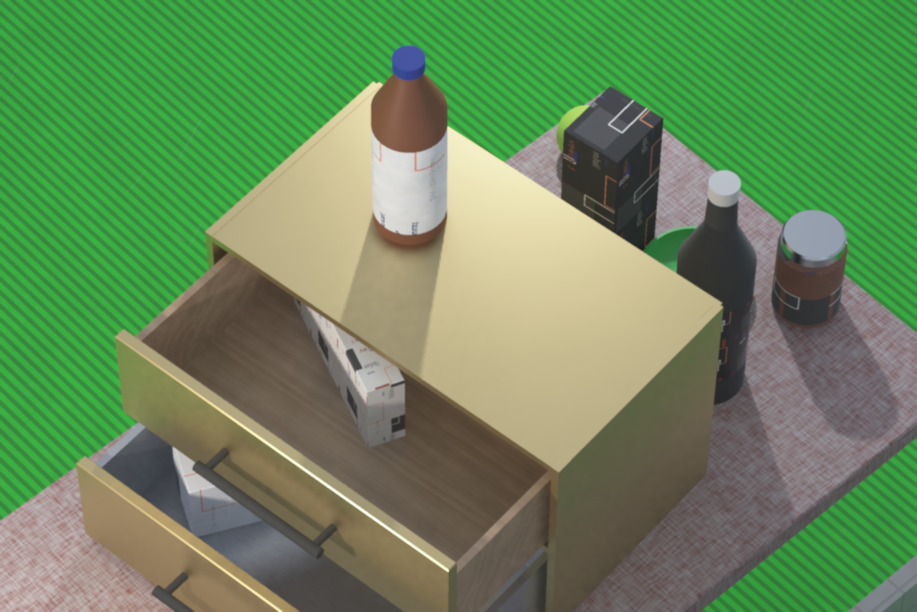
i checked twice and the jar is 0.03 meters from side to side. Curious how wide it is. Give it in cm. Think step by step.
Actual span = 3.0 cm, as given
Answer: 3.0 cm
